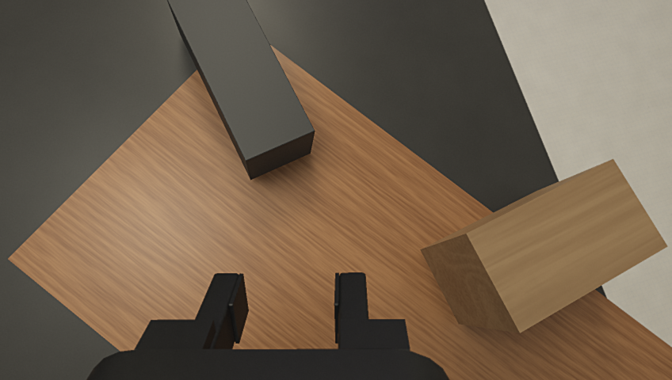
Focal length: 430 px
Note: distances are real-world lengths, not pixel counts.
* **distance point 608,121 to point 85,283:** 121.3 centimetres
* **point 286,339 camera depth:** 26.9 centimetres
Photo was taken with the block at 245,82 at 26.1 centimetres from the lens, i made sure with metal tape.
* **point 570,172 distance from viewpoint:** 105.4 centimetres
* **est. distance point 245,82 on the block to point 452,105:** 15.4 centimetres
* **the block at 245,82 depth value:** 26.1 centimetres
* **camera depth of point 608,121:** 110.2 centimetres
